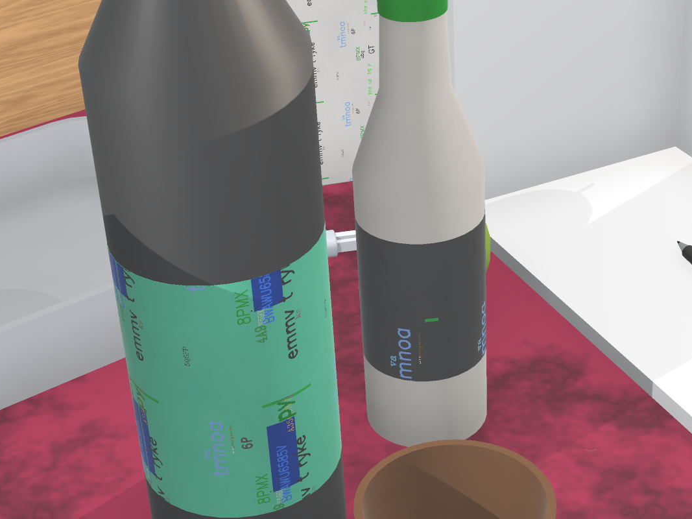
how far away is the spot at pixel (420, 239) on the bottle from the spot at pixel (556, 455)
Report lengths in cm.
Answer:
approximately 13.3 centimeters
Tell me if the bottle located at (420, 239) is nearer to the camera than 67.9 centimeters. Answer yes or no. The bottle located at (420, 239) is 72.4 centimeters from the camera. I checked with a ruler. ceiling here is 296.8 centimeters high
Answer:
no
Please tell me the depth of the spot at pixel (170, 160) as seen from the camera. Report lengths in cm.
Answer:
approximately 59.1 centimeters
